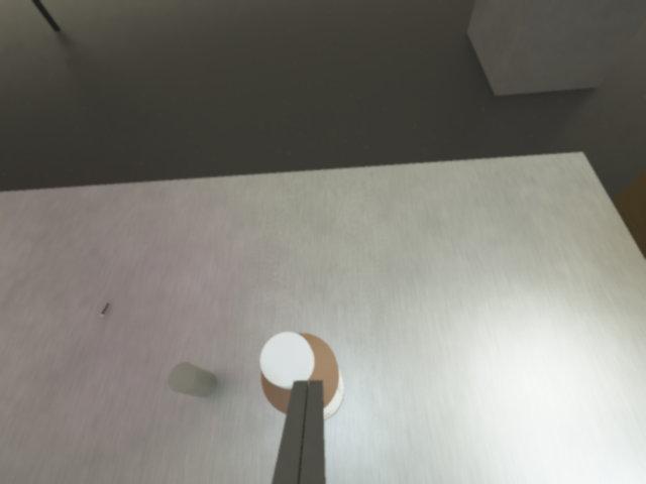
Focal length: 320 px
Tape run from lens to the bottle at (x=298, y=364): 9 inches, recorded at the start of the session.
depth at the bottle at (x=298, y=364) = 9 inches
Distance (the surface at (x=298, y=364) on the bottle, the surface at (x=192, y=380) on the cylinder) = 8 inches
